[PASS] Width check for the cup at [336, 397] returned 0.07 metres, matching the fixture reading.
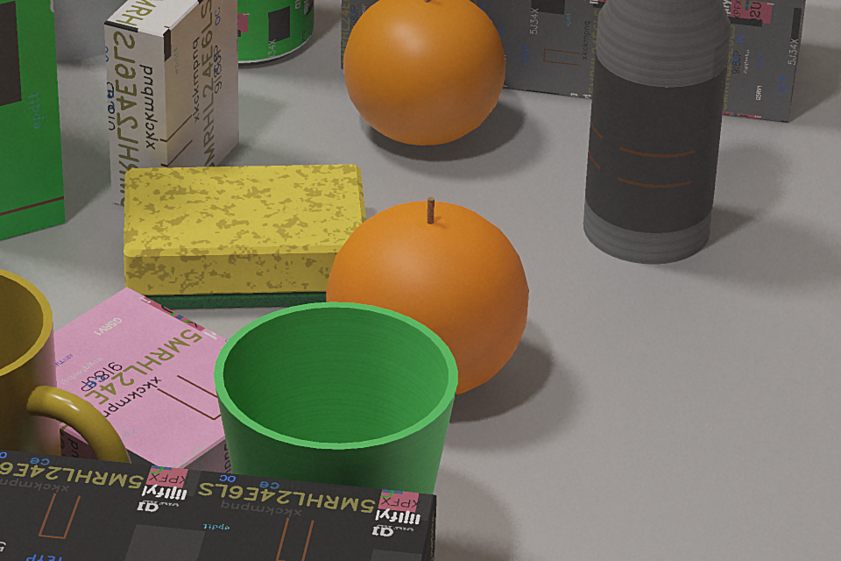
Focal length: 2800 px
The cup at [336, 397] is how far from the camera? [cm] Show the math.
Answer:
Physical span ≈ 7.0 cm (from the question)
Edge pixels: (214, 380), (452, 404)
Span in the image = sqrt((452 - 214)^2 + (404 - 380)^2) = 239 px
Depth = focal length * physical span / span in the image = 2800 * 7.0 / 239 = 82.0 cm
